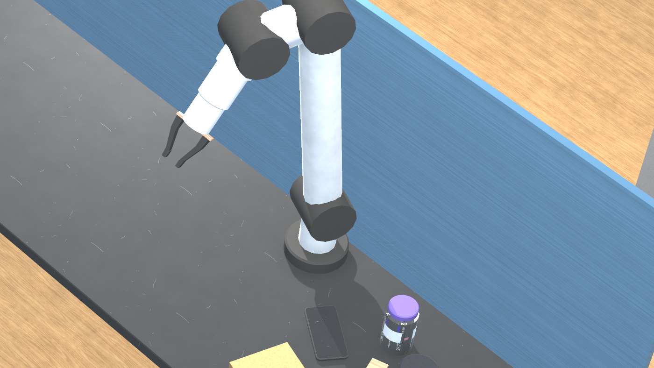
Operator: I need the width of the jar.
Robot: 0.07 m
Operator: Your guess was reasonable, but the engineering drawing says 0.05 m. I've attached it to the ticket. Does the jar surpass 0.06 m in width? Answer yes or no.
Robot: no
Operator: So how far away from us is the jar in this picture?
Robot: 3.09 m
